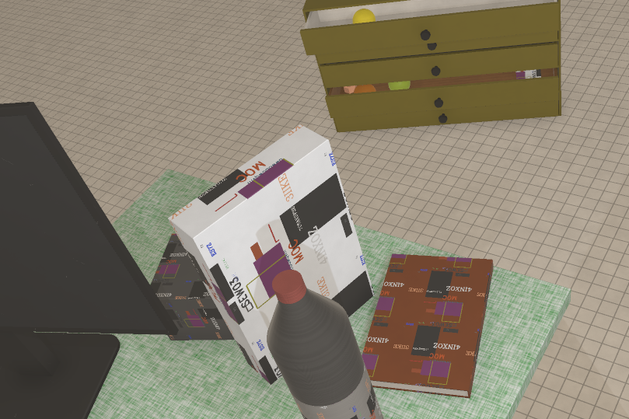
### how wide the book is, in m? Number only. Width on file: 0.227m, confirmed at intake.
0.227

